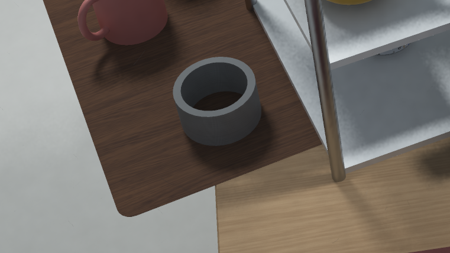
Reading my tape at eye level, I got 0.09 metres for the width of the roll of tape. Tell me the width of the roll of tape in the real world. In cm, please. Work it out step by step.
True size ≈ 9.0 cm (from the question)
Answer: 9.0 cm
